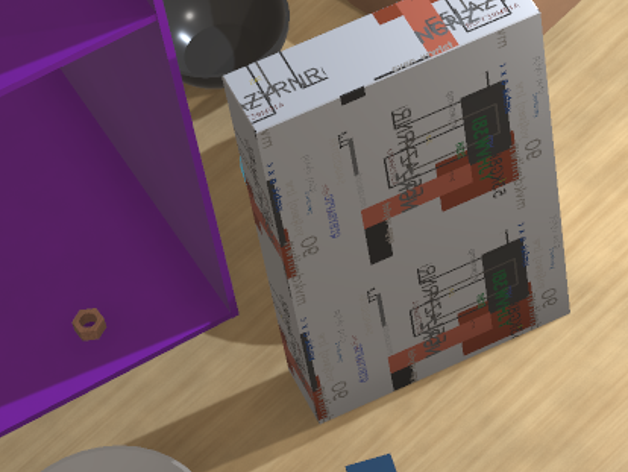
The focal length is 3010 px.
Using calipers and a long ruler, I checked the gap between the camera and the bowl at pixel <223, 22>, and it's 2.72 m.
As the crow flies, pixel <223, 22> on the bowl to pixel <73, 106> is 0.16 m.
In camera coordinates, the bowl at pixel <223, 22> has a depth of 2.72 m.
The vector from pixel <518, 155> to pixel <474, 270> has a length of 0.12 m.
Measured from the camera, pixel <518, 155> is 2.3 m away.
